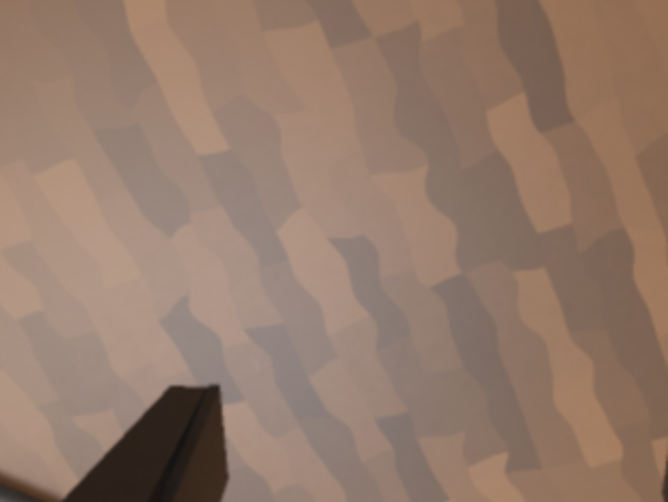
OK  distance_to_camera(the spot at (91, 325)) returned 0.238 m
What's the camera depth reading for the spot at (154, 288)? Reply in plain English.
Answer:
Measured from the camera, the spot at (154, 288) is 0.23 m away.
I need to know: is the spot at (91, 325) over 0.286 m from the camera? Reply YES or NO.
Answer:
NO
